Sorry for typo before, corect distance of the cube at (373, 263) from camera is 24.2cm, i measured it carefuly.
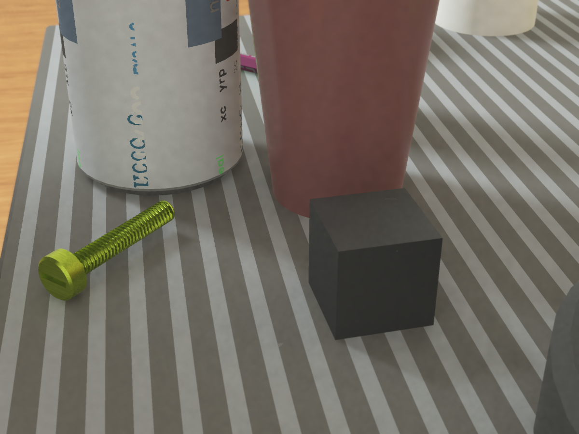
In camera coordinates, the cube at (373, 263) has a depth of 24.2cm.
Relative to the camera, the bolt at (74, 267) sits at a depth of 26.3cm.
